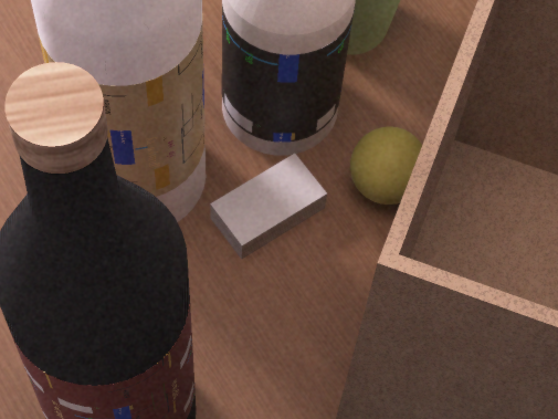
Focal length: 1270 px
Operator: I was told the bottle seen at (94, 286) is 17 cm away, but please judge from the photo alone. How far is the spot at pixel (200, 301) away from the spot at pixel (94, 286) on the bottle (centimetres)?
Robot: 23.6
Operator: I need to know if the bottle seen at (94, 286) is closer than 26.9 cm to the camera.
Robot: nope
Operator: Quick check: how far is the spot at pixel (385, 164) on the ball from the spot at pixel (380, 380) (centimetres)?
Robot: 16.3
